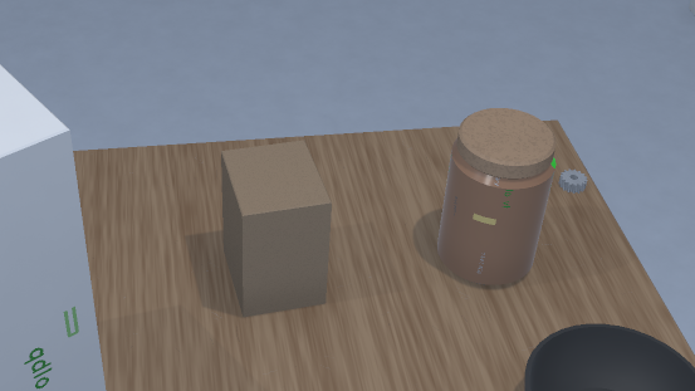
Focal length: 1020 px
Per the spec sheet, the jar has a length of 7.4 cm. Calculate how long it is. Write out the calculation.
Physical span ≈ 7.4 cm (from the question)
No estimate is needed, so the answer is 7.4 cm.
